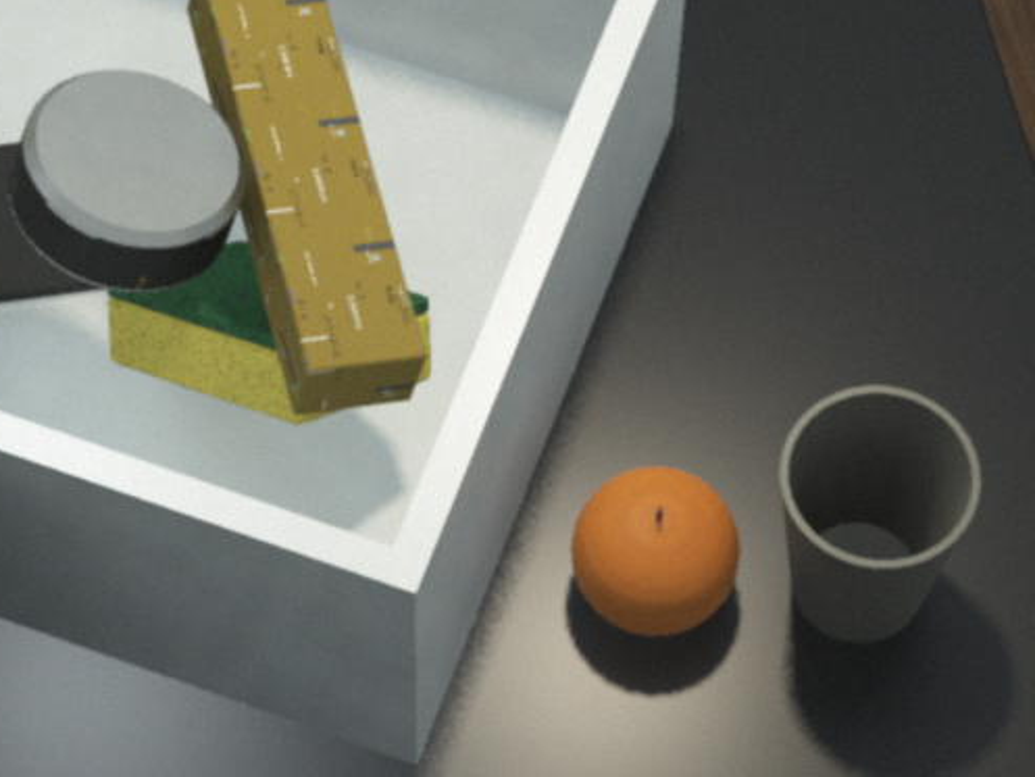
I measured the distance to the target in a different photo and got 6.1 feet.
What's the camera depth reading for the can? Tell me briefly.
It's 5.5 feet away.
